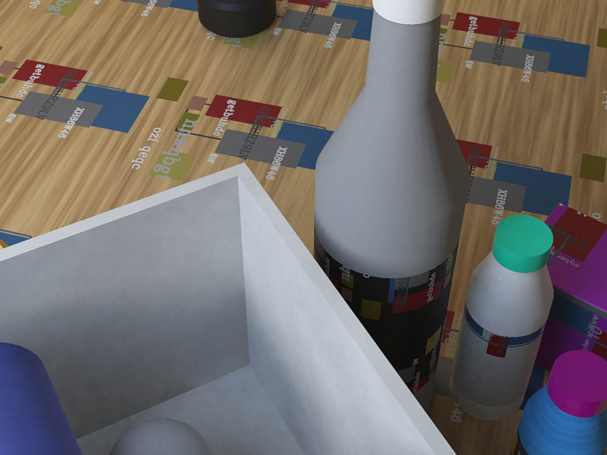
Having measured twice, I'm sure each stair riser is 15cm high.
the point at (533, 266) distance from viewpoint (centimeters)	51.4
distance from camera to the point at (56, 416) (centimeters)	45.9
